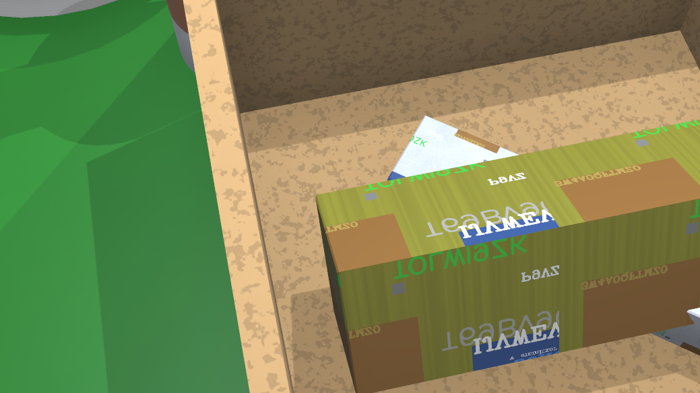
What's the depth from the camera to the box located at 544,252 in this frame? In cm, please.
42.6 cm
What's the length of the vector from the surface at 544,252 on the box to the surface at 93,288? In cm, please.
24.4 cm
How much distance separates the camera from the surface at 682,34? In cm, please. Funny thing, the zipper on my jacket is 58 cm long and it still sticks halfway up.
59.1 cm
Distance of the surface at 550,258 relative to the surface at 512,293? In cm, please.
2.4 cm
